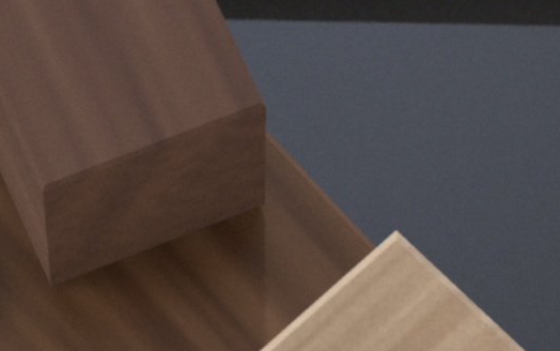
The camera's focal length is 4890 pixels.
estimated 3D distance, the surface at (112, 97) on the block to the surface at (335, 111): 0.369 m
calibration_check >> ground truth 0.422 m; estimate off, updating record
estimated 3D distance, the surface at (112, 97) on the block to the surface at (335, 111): 0.422 m
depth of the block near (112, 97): 0.74 m
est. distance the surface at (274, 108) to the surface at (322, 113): 0.011 m
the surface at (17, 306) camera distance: 0.765 m
